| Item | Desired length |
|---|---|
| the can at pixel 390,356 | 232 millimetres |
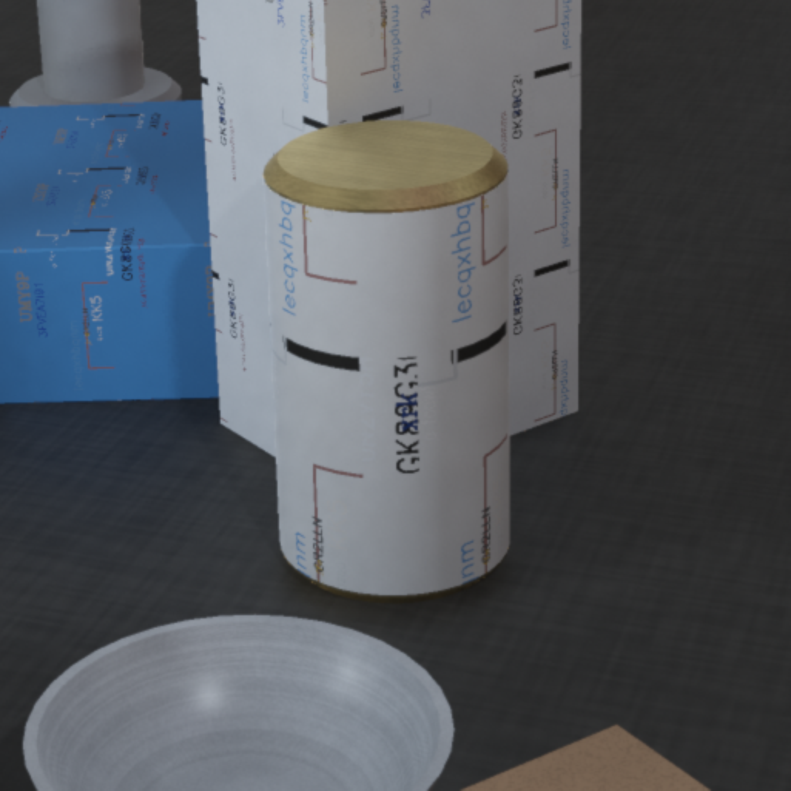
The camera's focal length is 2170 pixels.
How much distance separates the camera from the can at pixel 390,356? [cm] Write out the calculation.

Physical size ≈ 13.3 cm
Edge pixels: (385, 120), (388, 602)
Apparent size = sqrt((388 - 385)^2 + (602 - 120)^2) = 482 px
Distance from the camera = focal length * physical size / apparent size = 2170 * 13.3 / 482 = 59.9 cm
